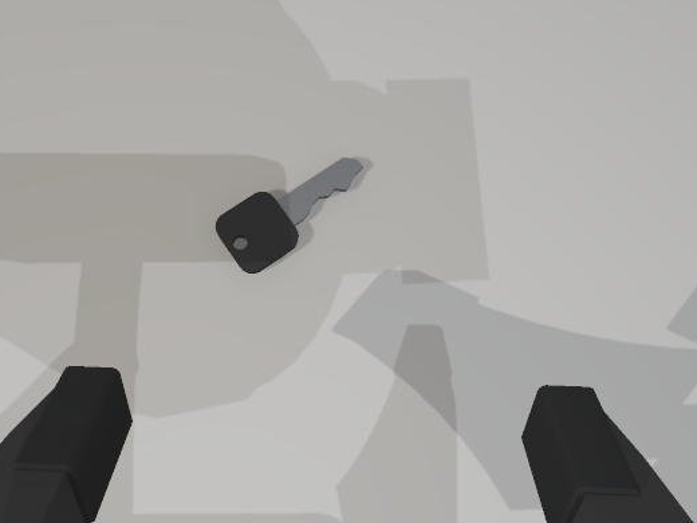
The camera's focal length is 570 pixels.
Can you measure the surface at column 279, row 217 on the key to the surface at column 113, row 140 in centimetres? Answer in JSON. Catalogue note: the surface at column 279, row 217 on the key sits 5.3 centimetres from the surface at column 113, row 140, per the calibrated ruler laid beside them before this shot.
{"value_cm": 5.3}

